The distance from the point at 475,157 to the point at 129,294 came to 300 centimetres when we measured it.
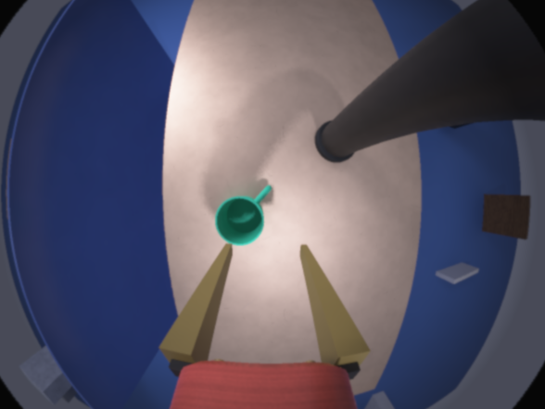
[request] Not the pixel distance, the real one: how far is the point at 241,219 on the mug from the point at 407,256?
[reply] 42.9 centimetres
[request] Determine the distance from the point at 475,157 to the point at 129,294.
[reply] It's 300 centimetres, as stated.
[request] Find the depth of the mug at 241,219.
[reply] Depth: 38.7 centimetres.
